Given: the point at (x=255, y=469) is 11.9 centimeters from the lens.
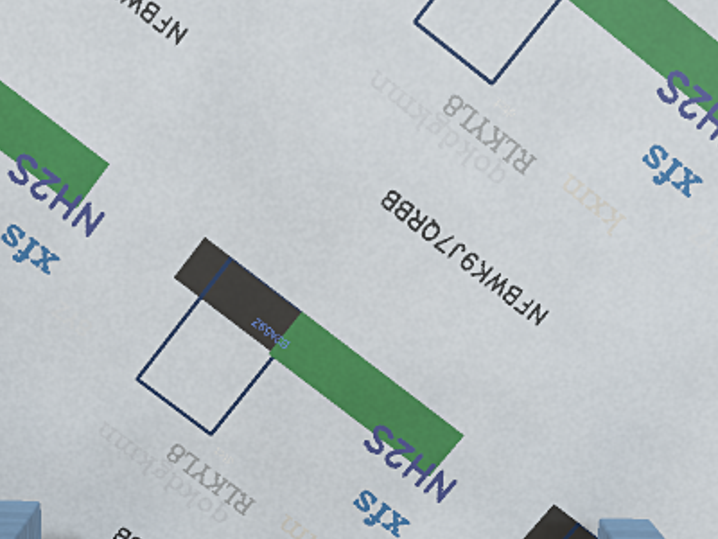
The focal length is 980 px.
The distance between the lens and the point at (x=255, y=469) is 11.9 centimeters.
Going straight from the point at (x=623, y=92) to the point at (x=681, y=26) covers 0.9 centimeters.
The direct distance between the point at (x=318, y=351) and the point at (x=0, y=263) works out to 3.9 centimeters.
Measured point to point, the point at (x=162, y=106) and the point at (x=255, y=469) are 4.5 centimeters apart.
